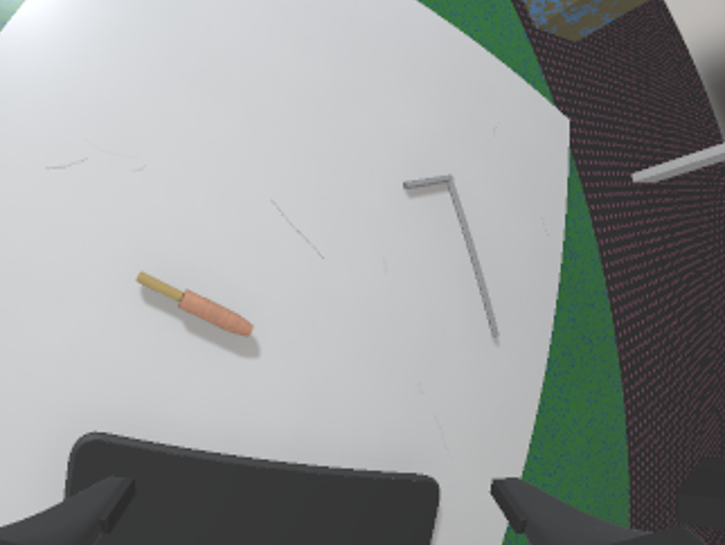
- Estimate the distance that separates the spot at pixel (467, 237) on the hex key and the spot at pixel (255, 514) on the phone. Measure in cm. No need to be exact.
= 16
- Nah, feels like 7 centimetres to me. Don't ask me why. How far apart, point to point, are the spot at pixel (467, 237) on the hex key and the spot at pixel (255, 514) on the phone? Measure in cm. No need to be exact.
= 16
